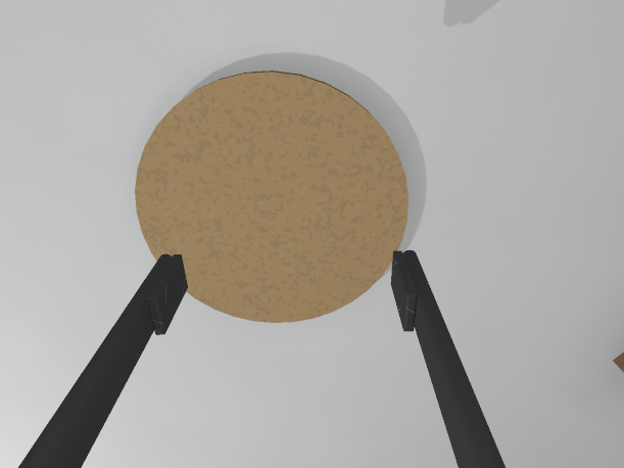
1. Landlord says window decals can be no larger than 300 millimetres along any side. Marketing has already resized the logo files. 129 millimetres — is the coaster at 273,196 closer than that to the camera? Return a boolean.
false
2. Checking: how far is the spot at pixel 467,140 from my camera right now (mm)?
150 millimetres
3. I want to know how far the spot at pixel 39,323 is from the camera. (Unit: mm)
185 millimetres
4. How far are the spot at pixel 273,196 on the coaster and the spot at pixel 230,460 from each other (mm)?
164 millimetres
